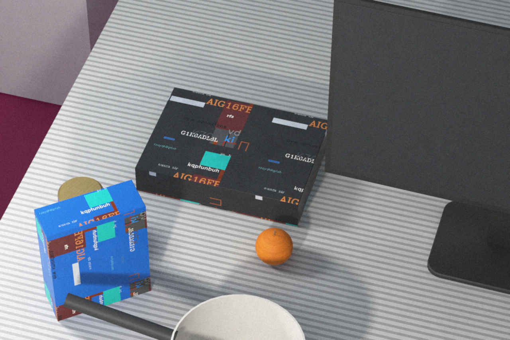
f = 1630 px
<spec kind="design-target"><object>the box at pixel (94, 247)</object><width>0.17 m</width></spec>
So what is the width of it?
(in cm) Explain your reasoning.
Distance from the camera ≈ 250.2 cm
Edge pixels: (42, 266), (147, 234)
Span in the image = √((147 − 42)² + (266 − 234)²) = 110 px
Actual span = distance from the camera × span in the image ÷ focal length = 250.2 × 110 ÷ 1630 = 16.9 cm
